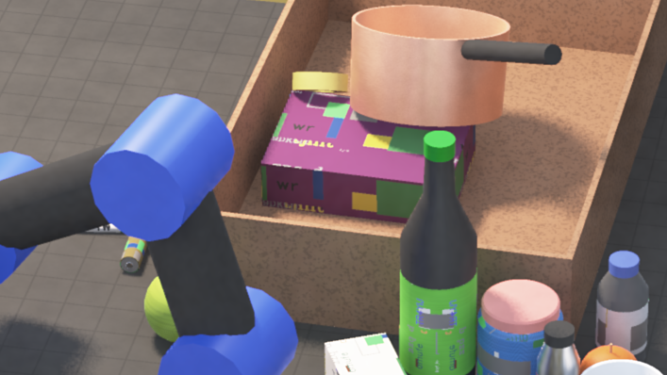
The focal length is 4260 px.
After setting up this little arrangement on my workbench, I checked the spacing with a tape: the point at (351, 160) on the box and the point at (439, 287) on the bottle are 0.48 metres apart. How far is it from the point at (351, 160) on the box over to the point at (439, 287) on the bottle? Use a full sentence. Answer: The 3D distance between the point at (351, 160) on the box and the point at (439, 287) on the bottle comes to 0.48 metres.
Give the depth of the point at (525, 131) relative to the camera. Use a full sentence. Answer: Measured from the camera, the point at (525, 131) is 5.68 metres away.
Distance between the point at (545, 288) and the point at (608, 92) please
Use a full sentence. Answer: Measured in 3D, the distance from the point at (545, 288) to the point at (608, 92) is 0.7 metres.
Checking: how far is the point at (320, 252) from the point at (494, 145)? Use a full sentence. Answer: Between the point at (320, 252) and the point at (494, 145), the distance is 0.48 metres.
